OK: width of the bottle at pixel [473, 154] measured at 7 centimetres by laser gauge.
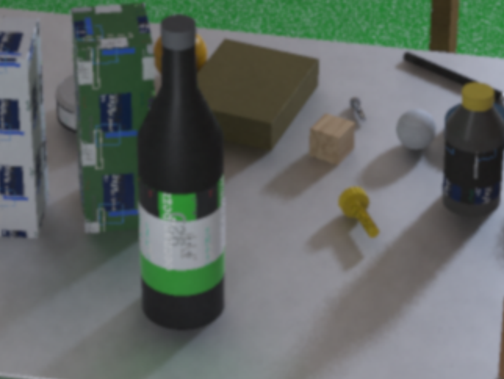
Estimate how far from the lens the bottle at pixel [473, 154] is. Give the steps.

True size = 7.0 cm, as given
Edge pixels: (444, 148), (503, 151)
Size in pixels = sqrt((503 - 444)^2 + (151 - 148)^2) = 59 px
Focal length ≈ 2540 px
Depth = focal length * true size / size in pixels = 2540 * 7.0 / 59 = 301.4 cm
